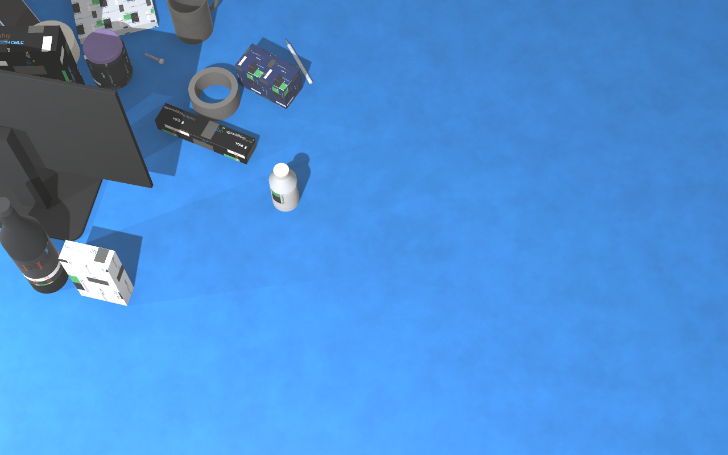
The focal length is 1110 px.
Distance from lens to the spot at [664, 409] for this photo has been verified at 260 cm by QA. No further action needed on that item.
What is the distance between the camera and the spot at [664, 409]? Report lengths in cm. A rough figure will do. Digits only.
260
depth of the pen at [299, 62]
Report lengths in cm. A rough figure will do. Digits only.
303
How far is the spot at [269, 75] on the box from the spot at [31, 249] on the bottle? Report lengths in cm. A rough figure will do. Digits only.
78
